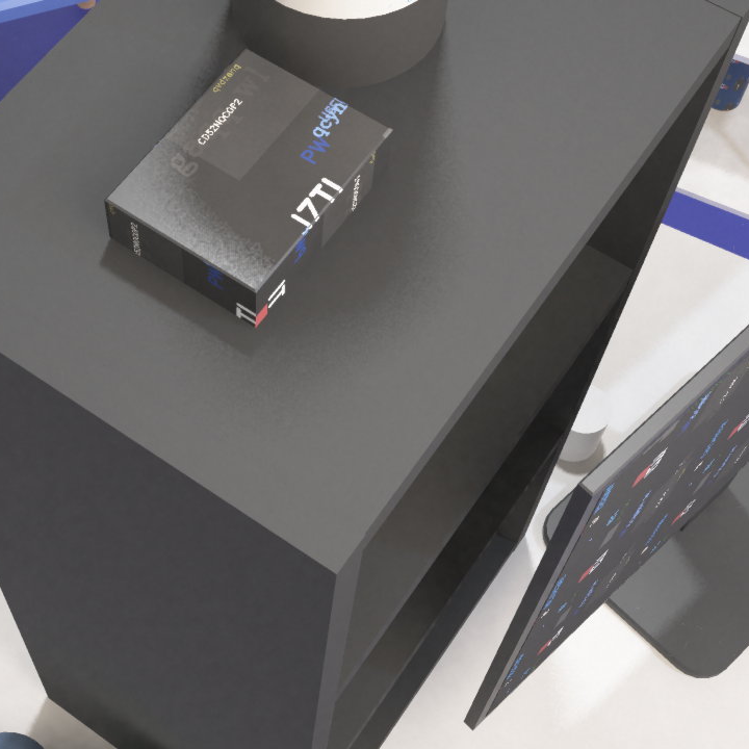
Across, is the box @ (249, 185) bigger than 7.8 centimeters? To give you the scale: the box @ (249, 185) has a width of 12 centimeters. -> yep
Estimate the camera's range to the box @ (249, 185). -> 70.4 centimeters
